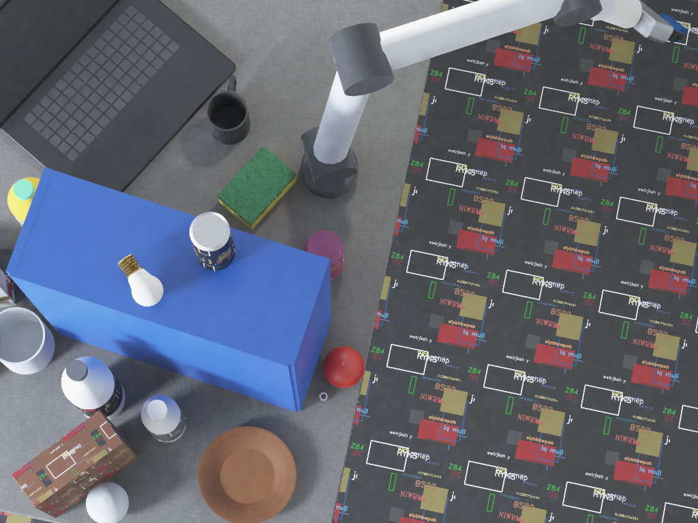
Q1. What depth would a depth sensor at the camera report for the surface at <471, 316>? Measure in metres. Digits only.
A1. 3.86

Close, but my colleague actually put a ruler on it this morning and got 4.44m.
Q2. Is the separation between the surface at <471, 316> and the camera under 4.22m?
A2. No

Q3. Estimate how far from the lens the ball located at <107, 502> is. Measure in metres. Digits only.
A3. 3.38

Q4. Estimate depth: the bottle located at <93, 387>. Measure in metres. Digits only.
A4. 3.24

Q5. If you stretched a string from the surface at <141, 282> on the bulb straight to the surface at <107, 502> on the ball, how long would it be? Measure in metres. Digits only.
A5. 0.61

